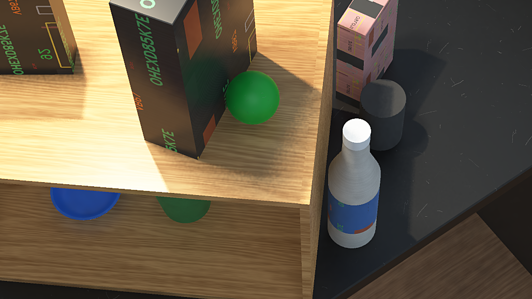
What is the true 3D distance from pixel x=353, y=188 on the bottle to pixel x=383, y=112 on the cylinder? Roughly 16.2 centimeters.
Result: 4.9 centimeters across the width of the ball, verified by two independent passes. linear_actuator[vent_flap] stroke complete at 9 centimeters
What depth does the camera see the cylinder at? Roughly 128 centimeters.
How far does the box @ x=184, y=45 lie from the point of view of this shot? Roughly 91.2 centimeters.
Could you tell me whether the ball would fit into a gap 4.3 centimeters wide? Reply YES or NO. NO.
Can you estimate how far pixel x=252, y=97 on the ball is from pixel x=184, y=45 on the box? Roughly 13.5 centimeters.
